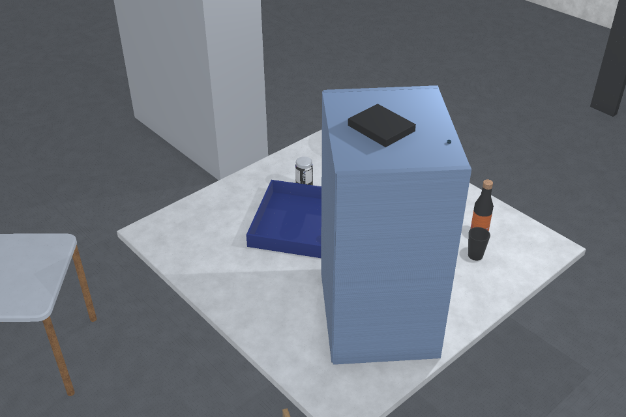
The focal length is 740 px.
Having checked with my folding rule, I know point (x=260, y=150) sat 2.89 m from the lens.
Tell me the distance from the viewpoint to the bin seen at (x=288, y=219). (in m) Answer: 1.85 m
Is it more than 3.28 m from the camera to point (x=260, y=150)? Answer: Nope
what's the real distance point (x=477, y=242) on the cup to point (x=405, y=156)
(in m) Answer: 0.53 m
